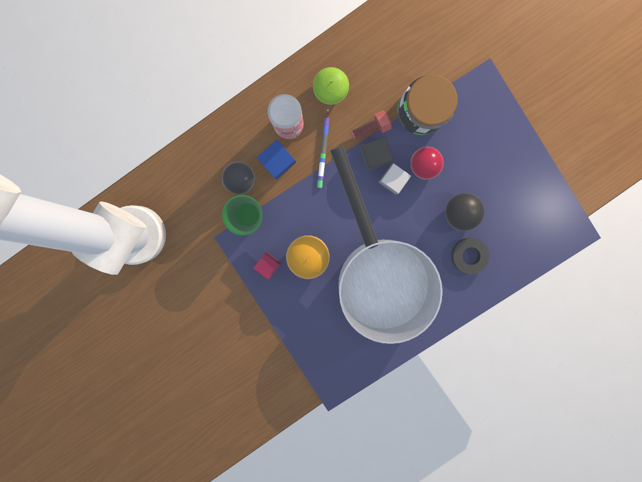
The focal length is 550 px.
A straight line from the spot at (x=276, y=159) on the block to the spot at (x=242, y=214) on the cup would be 122 mm long.
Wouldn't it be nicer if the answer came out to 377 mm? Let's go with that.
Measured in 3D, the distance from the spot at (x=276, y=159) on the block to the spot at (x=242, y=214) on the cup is 122 mm.
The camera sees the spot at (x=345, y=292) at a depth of 1001 mm.
